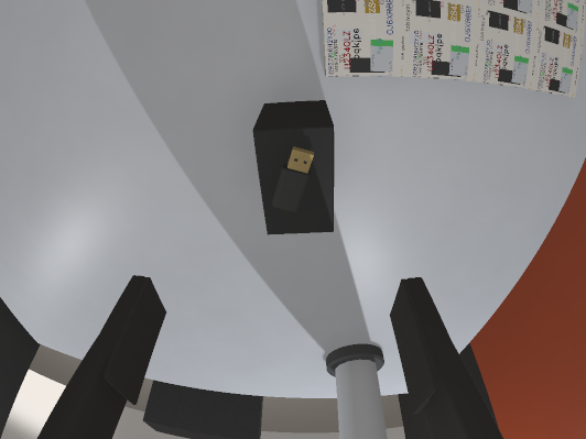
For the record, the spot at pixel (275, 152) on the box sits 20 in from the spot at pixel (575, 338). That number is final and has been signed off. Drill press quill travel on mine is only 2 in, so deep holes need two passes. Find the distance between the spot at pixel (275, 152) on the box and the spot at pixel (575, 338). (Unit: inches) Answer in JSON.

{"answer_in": 20}

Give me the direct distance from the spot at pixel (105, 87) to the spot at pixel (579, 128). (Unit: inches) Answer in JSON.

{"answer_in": 15.4}

